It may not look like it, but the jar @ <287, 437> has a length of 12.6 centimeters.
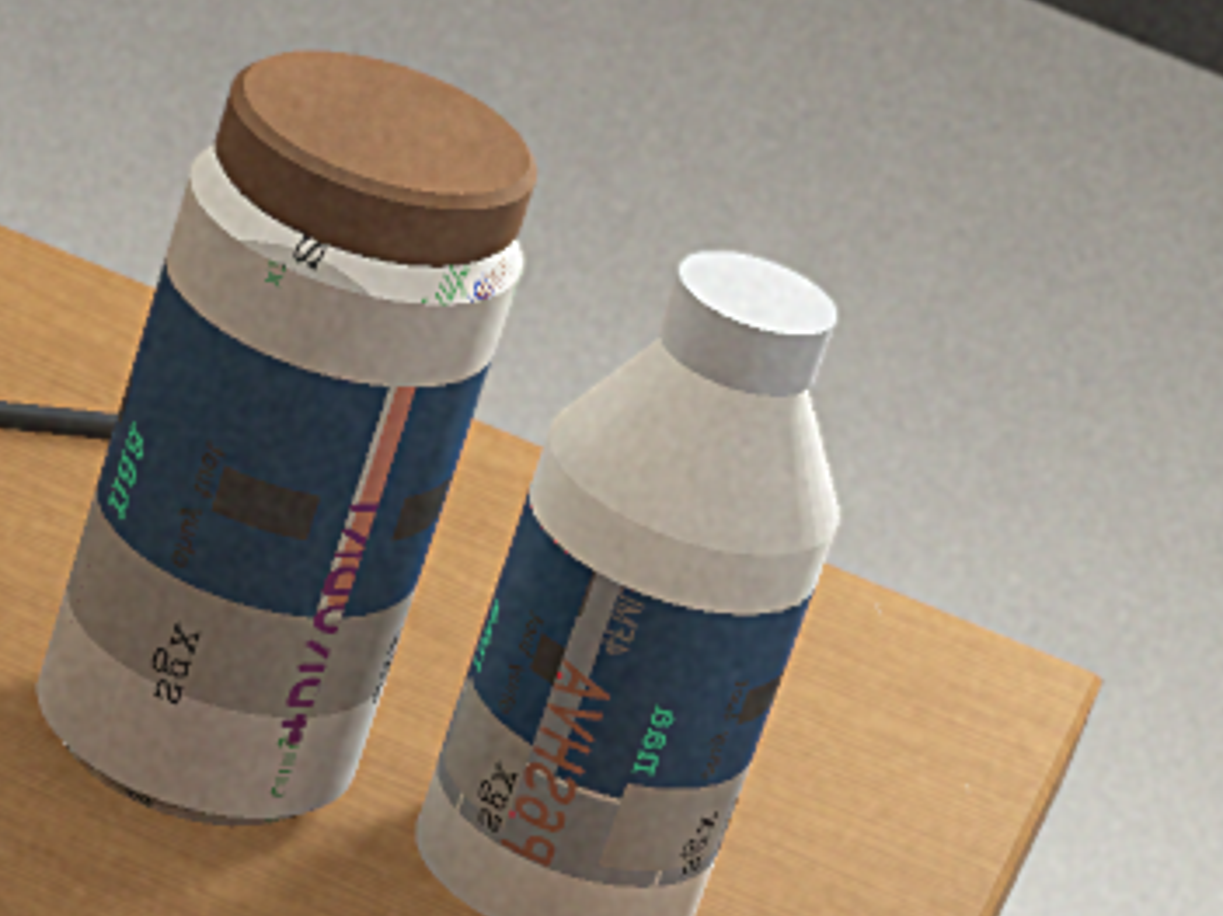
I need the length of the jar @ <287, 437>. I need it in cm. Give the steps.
Physical size ≈ 12.6 cm (your figure)
There's nothing to calculate: the length is 12.6 cm.
